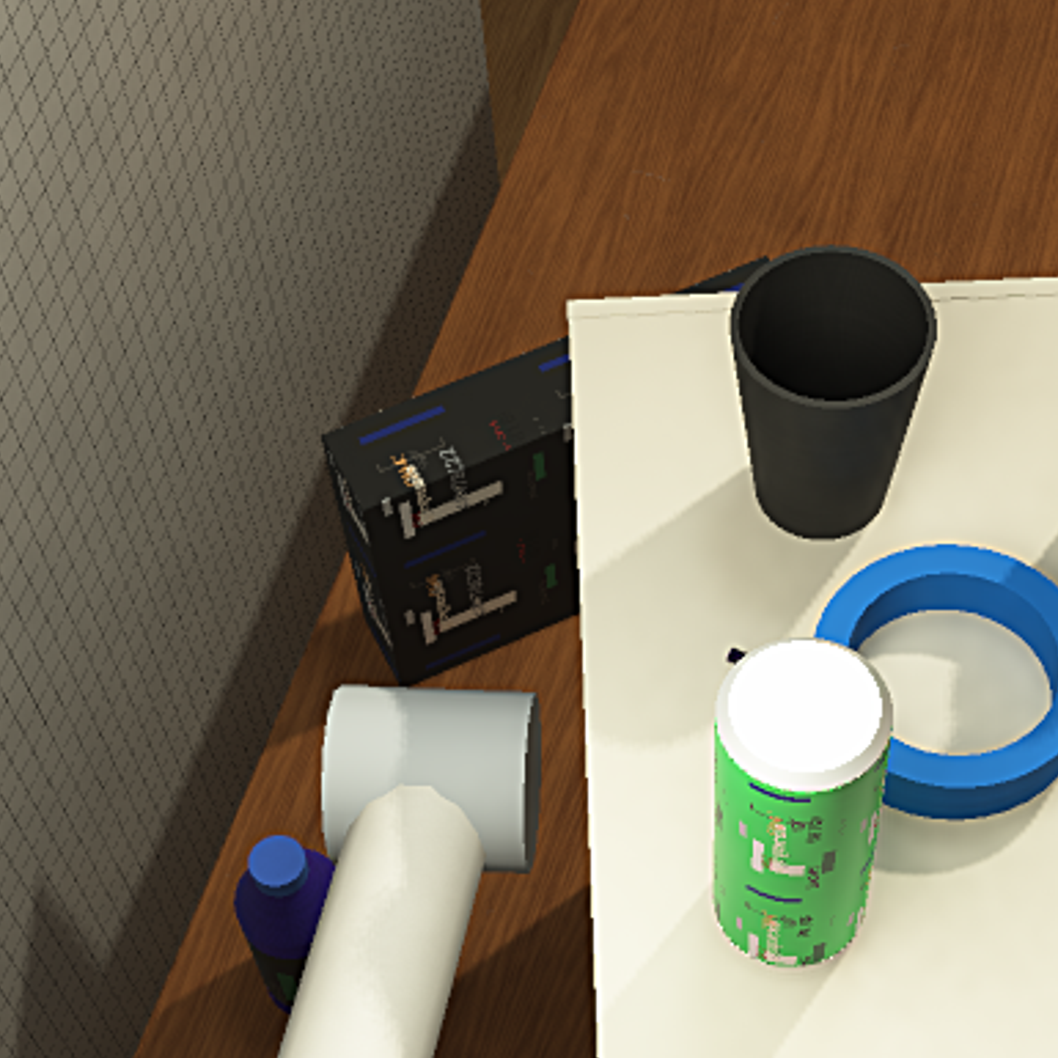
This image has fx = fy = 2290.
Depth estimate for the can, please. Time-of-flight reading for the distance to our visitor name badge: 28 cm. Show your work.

Physical size ≈ 5.0 cm
Edges: (715, 802), (880, 802)
Size in pixels = 880 - 715 = 165 px
Depth = focal length × physical size / size in pixels = 2290 × 5.0 / 165 = 69.4 cm
